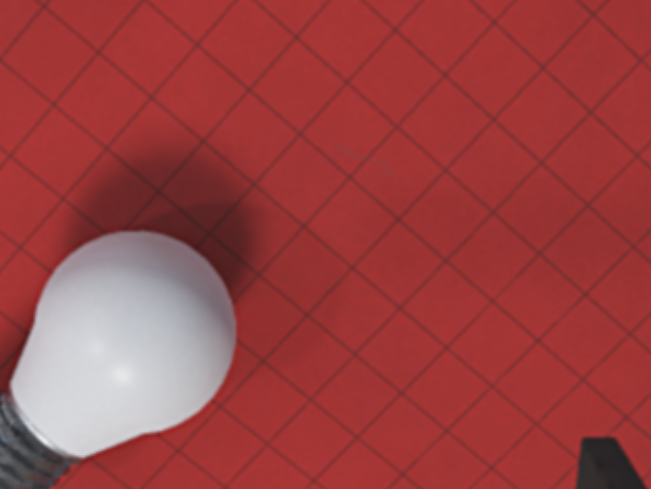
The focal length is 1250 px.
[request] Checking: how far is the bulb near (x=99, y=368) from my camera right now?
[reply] 14.5 centimeters.
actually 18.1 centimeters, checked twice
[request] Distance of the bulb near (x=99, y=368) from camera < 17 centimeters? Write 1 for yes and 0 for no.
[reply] 0
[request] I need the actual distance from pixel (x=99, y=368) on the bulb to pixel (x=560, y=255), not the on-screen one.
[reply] 8.4 centimeters.
